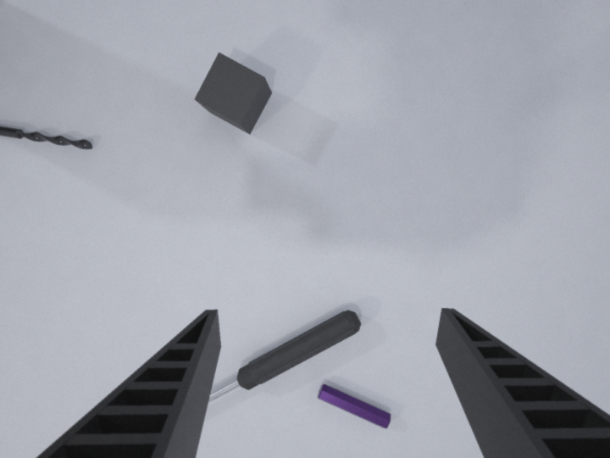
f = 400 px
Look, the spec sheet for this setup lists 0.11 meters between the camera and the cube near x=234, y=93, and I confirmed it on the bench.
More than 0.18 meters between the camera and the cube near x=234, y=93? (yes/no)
no
